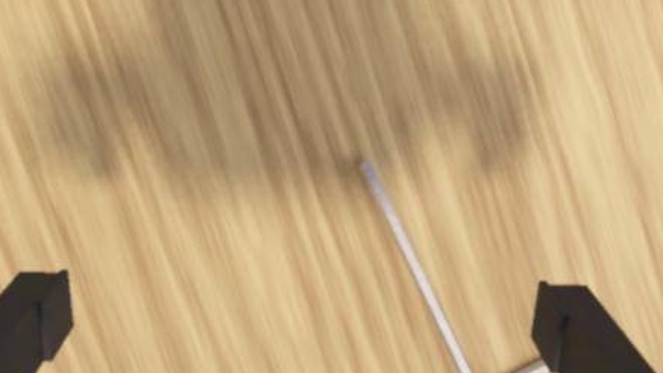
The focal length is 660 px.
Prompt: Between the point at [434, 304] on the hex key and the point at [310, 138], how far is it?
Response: They're about 6.4 cm apart.

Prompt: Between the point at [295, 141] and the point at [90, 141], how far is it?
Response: 6.2 cm

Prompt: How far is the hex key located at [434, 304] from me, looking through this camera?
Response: 20.8 cm, roughly.

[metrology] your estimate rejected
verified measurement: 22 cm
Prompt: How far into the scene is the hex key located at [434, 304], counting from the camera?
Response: Using the given value, 22 cm.

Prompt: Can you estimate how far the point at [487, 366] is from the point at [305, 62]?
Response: 11.9 cm

